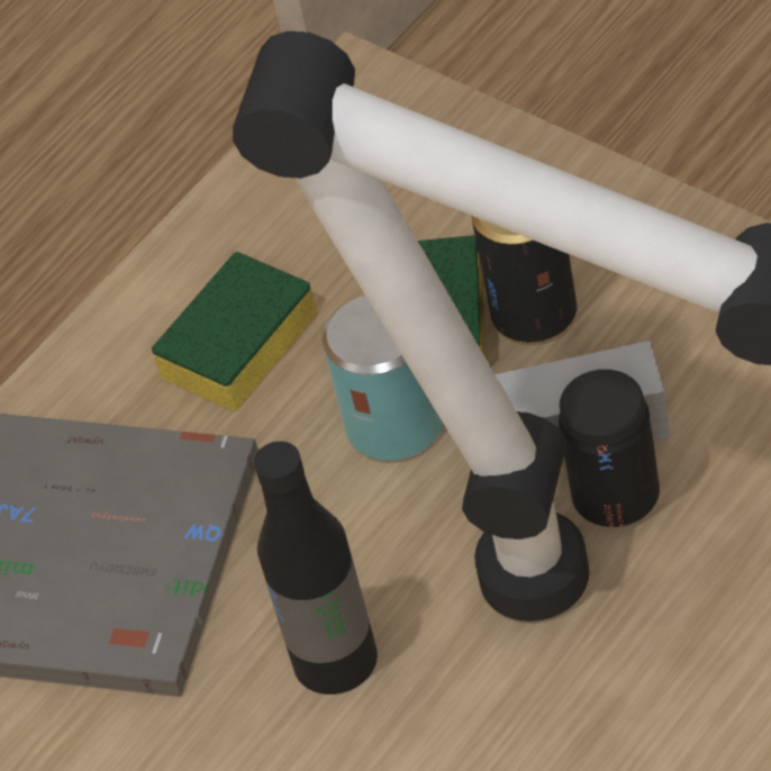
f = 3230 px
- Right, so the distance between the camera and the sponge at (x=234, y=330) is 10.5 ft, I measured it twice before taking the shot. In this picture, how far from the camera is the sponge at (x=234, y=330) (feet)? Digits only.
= 10.5
